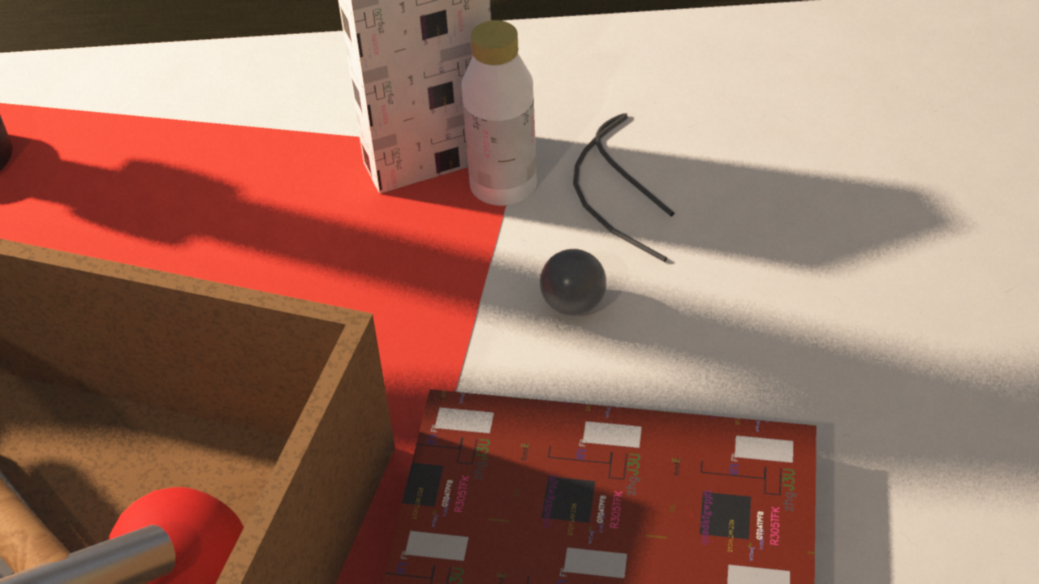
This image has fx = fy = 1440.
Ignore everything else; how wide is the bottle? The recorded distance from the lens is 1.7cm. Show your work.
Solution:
1.7cm can't be right, so I'll go by the picture.
Depth ≈ 94.9 cm
Opposite edges: (464, 114), (533, 110)
Span in the image = √((533 - 464)² + (114 - 110)²) = 69 px
Physical span = depth · span in the image / focal length = 94.9 · 69 / 1440 = 4.5 cm
